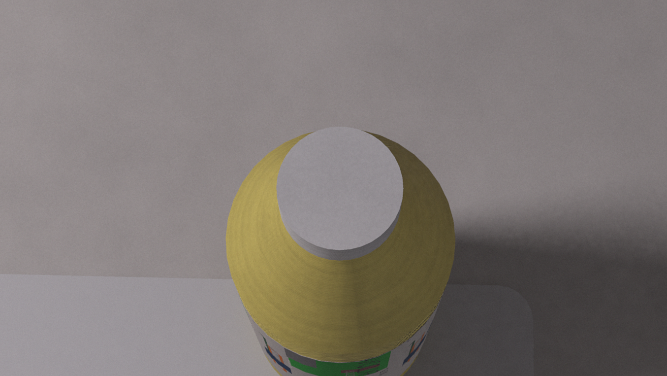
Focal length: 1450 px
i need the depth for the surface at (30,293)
536 millimeters
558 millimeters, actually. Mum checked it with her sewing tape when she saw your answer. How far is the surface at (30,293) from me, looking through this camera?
558 millimeters
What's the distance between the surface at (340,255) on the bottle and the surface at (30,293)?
232 millimeters
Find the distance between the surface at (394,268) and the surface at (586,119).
209 millimeters
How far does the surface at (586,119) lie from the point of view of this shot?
574 millimeters
